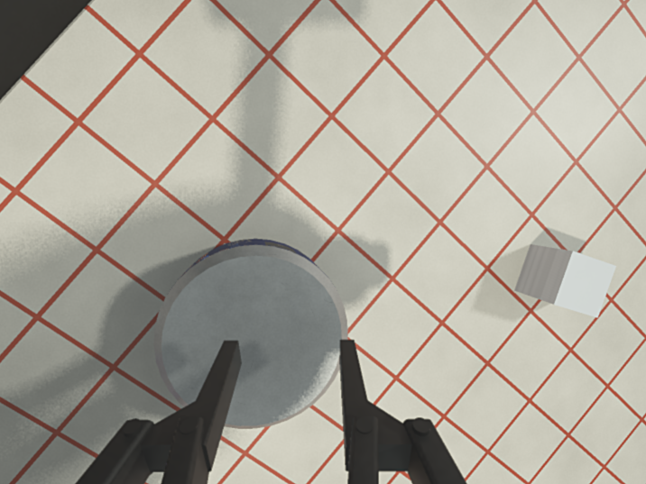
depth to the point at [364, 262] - 0.2 meters
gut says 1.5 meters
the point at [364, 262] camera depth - 0.2 meters
